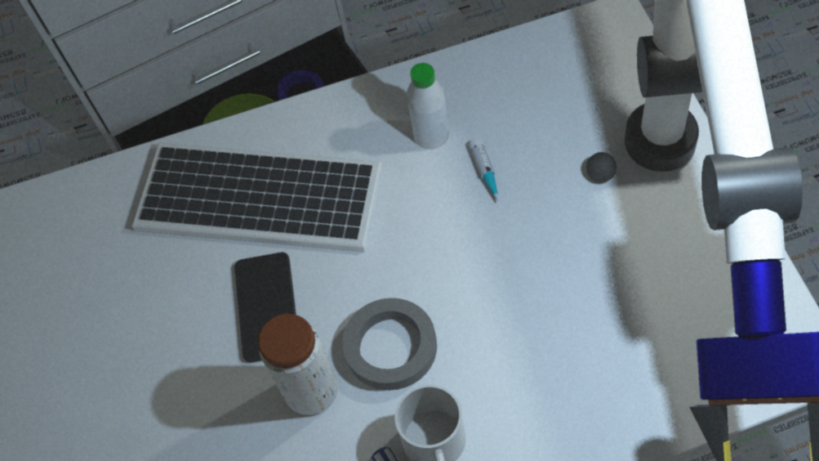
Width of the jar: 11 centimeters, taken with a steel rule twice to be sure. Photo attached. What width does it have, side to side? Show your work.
Actual size ≈ 11.0 cm (given)
No estimate is needed, so the answer is 11.0 cm.
